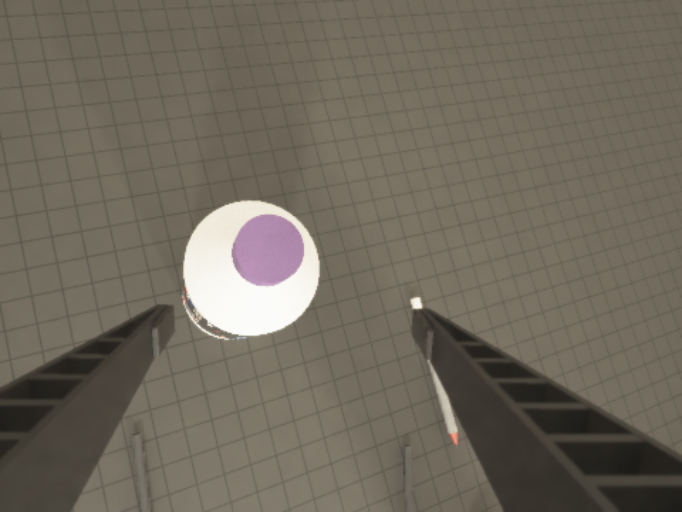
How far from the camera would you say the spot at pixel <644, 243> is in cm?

47.1

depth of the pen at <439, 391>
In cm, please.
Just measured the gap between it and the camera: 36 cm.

36

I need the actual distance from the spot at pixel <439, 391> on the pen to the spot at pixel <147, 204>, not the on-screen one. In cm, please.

25.6

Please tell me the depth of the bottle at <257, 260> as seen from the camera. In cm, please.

19.3

